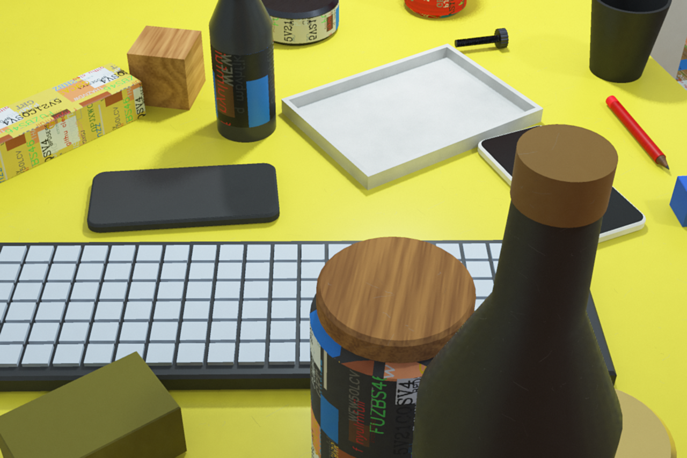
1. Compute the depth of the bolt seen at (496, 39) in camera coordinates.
About 37 inches.
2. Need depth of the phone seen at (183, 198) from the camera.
About 29.5 inches.
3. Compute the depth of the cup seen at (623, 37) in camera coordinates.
About 34 inches.
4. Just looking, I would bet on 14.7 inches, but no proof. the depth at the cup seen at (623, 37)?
About 34 inches.
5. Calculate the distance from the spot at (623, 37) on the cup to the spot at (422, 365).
About 20.2 inches.
